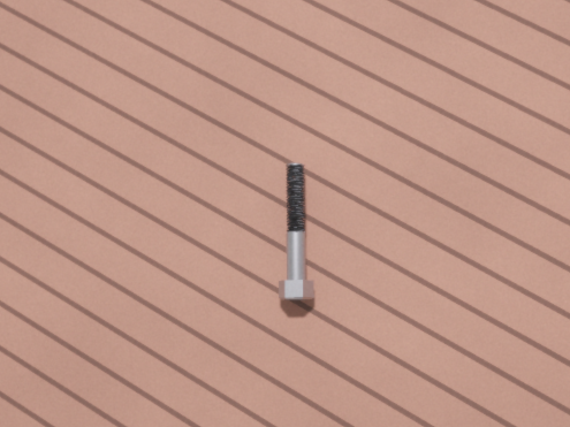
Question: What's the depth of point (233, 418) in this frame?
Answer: 29.3 cm

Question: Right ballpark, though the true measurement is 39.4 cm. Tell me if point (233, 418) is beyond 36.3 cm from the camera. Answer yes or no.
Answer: yes

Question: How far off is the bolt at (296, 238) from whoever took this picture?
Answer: 38.8 cm

